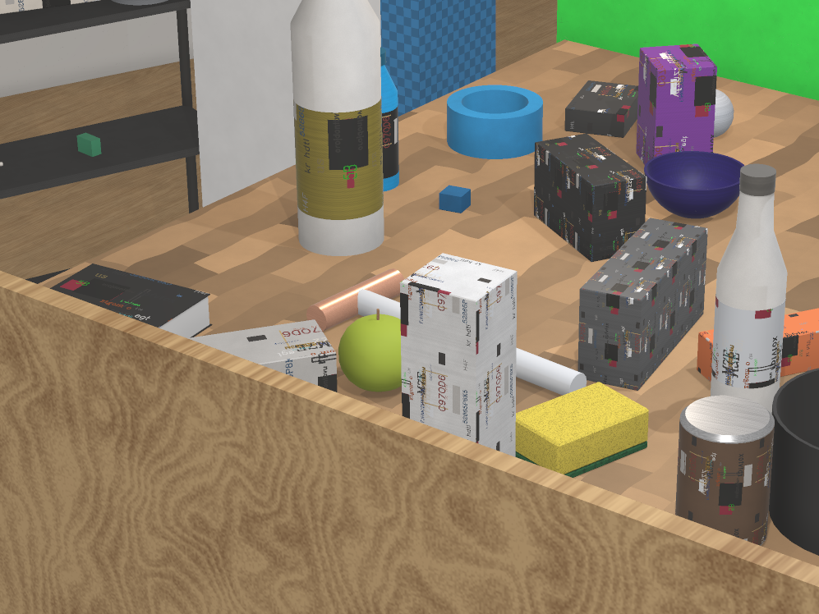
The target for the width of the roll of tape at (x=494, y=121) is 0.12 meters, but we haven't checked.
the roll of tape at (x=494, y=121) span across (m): 0.11
